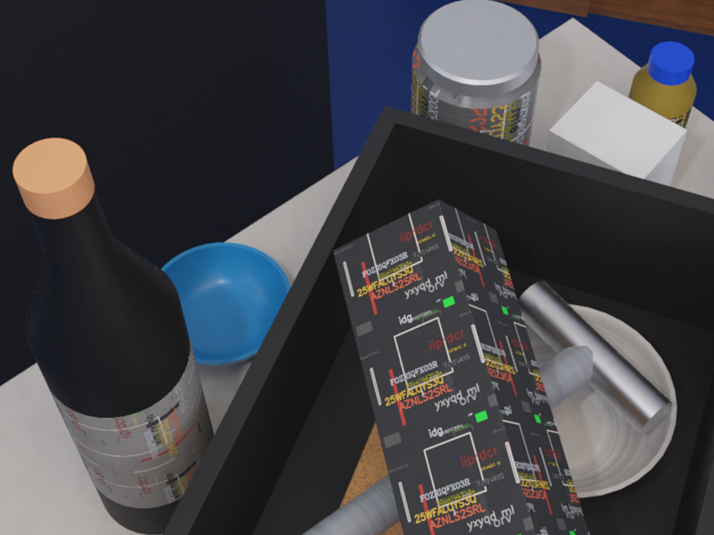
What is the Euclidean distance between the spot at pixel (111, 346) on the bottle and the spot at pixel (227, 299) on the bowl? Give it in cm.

25.6 cm

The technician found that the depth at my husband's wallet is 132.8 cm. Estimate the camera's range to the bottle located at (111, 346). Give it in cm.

55.9 cm

